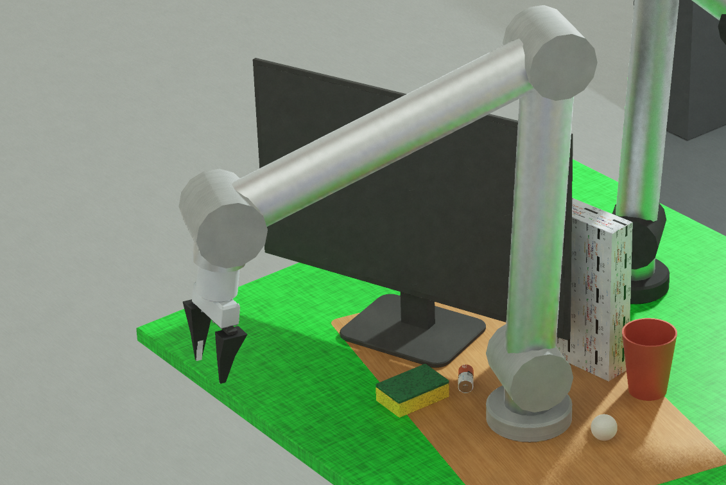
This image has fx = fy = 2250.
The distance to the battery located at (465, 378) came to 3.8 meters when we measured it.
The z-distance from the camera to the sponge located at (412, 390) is 3.8 meters.
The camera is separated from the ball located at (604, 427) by 3.6 meters.
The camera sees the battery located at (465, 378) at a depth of 3.8 meters.
